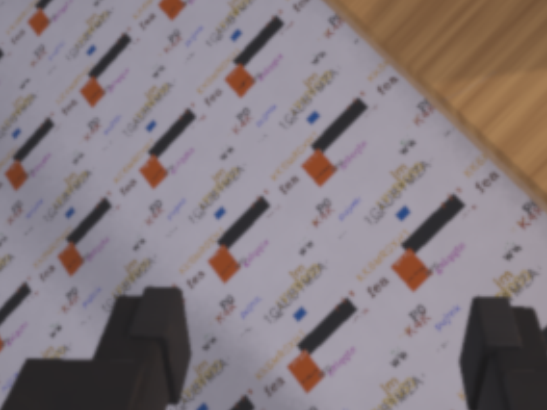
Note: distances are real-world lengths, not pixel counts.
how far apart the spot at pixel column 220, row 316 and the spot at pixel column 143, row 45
47.9 centimetres
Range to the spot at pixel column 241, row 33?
103.7 centimetres
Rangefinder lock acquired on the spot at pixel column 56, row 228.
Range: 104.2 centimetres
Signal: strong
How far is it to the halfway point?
52.1 centimetres
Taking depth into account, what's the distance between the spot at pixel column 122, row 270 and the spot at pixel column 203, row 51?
34.3 centimetres
